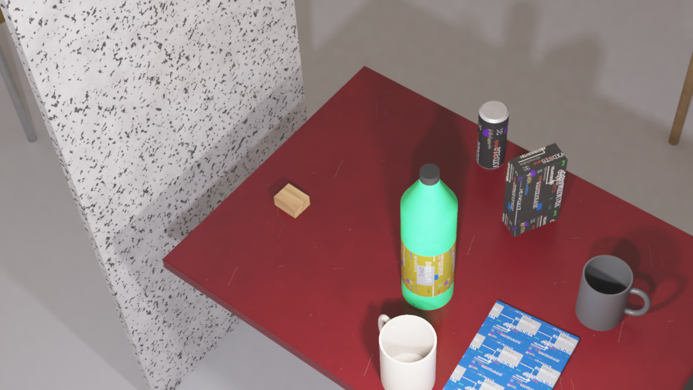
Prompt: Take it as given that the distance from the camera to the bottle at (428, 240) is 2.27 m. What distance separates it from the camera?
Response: 2.27 m

